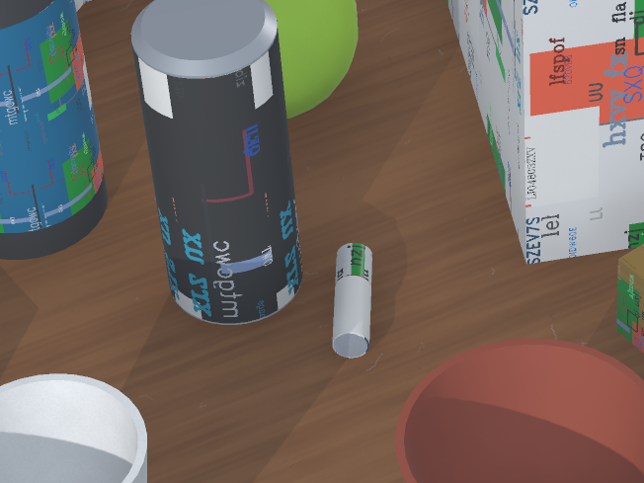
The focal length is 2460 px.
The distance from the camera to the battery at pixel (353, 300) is 95 centimeters.
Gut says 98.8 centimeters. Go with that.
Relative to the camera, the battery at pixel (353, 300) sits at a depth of 95 centimeters.
